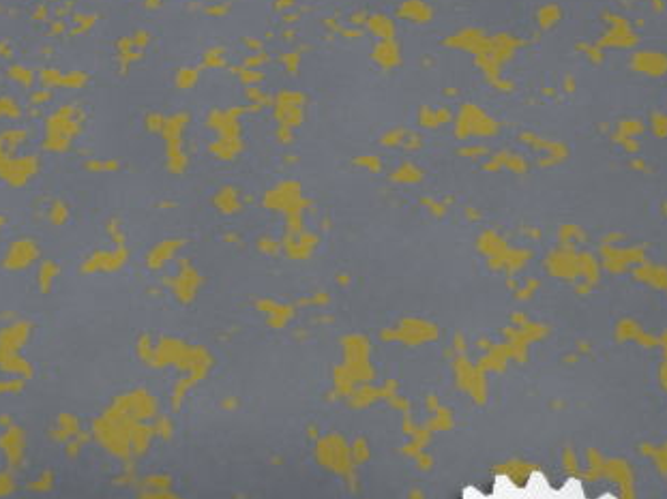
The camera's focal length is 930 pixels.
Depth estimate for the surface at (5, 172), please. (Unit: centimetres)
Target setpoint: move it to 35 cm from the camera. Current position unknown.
17.9 cm
